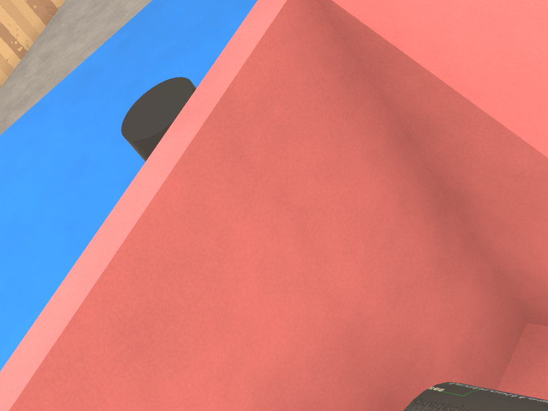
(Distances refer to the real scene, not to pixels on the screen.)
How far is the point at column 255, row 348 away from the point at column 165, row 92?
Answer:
approx. 4.5 inches
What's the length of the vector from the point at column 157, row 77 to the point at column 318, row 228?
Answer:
approx. 15.9 inches
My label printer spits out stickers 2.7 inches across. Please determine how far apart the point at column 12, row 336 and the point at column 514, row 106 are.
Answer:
approx. 14.3 inches
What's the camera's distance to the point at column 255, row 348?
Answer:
approx. 11.5 inches
